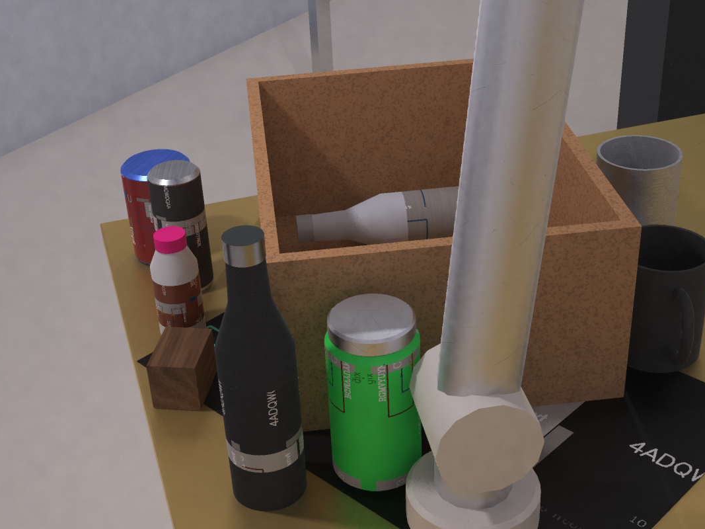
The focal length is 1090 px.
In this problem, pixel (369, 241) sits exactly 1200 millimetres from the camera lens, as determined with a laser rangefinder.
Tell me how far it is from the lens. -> 1200 millimetres.
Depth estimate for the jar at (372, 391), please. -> Approx. 830 millimetres.
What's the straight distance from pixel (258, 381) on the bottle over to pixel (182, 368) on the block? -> Approx. 179 millimetres.
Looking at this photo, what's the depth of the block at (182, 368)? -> Approx. 969 millimetres.
